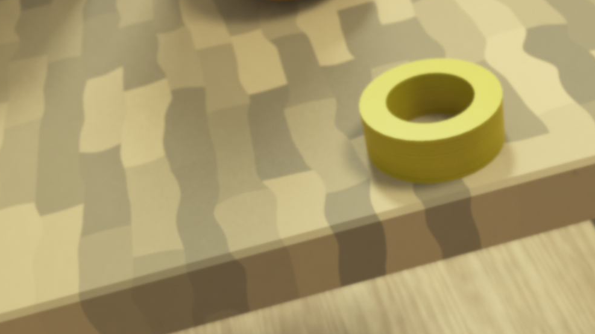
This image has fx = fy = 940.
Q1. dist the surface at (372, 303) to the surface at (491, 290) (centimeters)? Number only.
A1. 16.4

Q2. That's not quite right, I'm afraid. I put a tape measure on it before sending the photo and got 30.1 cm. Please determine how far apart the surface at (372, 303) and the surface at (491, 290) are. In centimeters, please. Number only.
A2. 30.1

